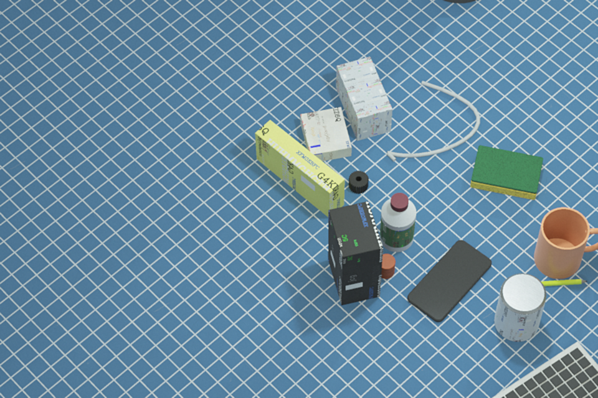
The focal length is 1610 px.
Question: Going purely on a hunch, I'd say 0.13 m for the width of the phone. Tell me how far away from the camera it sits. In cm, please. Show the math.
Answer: Actual size ≈ 7.2 cm
Edges: (433, 266), (465, 294)
Apparent size = √((465 - 433)² + (294 - 266)²) = 43 px
Depth = focal length · actual size / apparent size = 1610 · 7.2 / 43 = 269.6 cm
